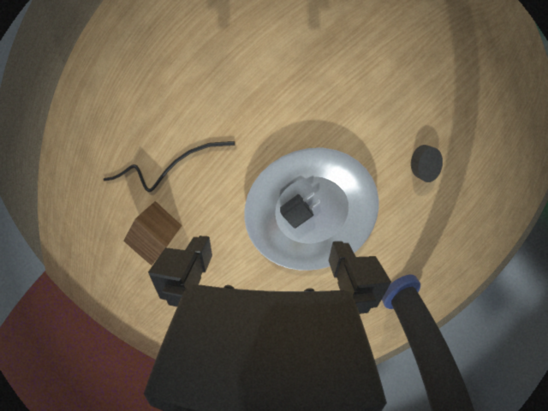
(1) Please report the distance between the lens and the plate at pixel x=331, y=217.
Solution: 25.5 centimetres
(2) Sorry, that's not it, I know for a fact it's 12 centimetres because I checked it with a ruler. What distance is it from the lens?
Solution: 12 centimetres
